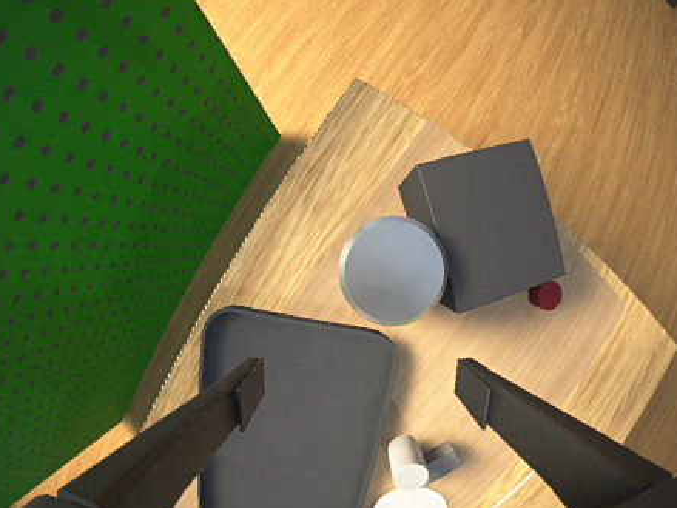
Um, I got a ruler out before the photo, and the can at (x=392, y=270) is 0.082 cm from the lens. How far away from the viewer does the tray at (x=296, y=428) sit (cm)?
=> 33.4 cm
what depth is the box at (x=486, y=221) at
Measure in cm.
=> 23.3 cm
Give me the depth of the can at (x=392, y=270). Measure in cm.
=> Roughly 22.1 cm. The 0.082 cm figure must have the wrong number or unit.
